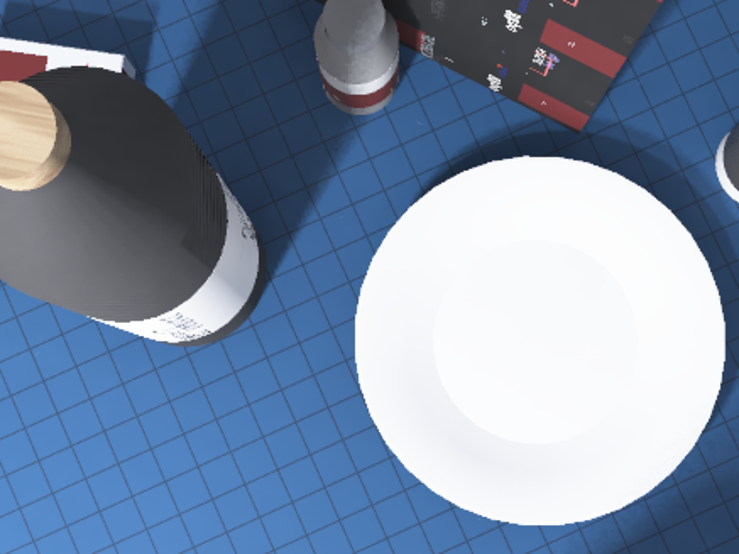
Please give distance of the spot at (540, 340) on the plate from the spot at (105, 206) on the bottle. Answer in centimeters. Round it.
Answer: ~32 centimeters
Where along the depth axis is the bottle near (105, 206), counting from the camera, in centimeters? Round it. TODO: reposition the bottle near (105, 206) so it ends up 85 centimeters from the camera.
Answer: ~40 centimeters
